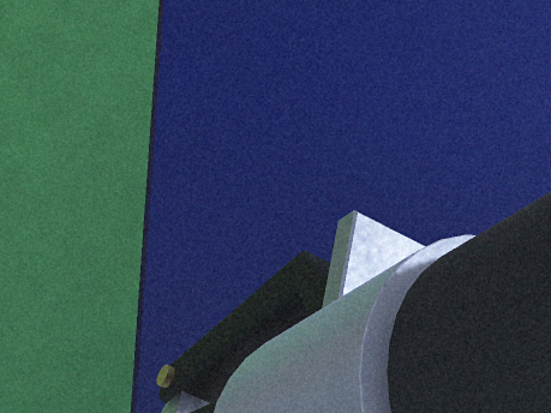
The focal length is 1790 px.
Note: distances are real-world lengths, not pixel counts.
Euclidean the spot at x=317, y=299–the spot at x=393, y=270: 0.059 metres
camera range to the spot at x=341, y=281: 0.305 metres
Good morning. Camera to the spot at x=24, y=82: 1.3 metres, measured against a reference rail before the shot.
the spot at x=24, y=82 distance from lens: 1.3 metres
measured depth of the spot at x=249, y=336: 0.312 metres
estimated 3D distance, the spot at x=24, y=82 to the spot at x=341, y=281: 1.041 metres
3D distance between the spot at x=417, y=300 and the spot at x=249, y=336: 0.09 metres
